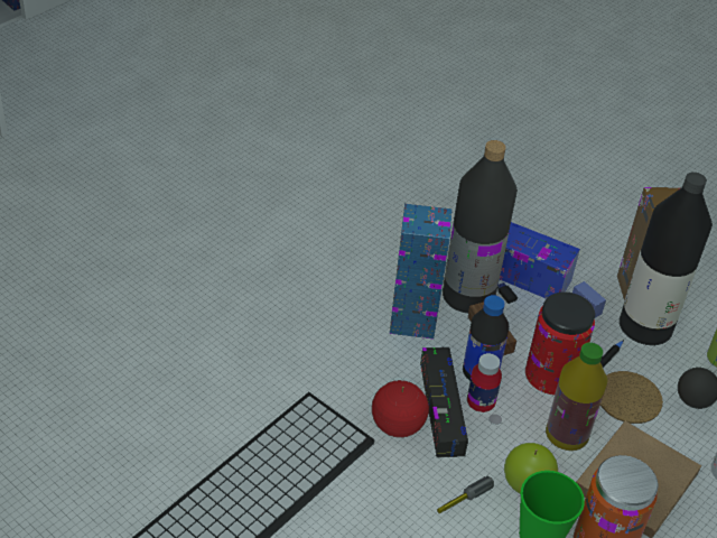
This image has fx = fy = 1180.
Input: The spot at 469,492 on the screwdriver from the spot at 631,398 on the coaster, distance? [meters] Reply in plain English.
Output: Roughly 0.33 meters in a straight line.
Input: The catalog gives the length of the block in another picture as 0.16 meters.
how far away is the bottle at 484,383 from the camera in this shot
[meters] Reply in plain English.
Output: Roughly 1.74 meters.
